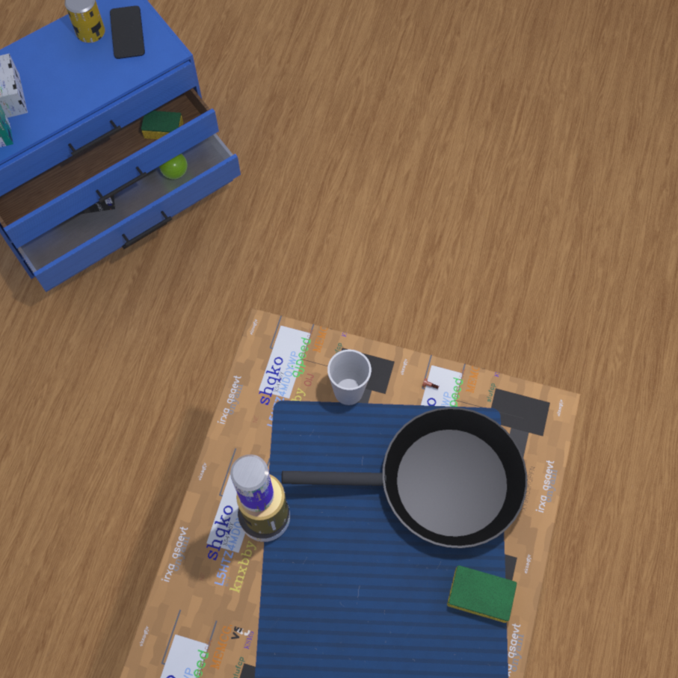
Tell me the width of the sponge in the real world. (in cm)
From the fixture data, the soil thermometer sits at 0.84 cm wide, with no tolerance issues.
It measures about 6 cm.

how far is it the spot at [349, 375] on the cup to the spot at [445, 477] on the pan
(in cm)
approx 24 cm

